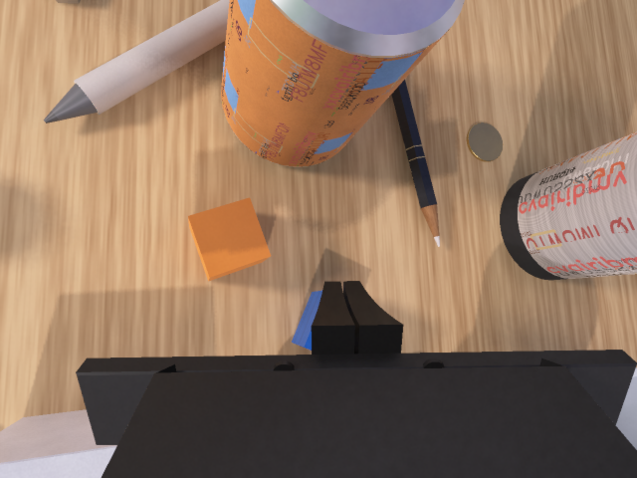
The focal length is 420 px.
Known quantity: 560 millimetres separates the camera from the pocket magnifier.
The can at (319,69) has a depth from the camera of 130 millimetres.
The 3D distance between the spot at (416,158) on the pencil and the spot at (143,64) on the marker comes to 145 millimetres.
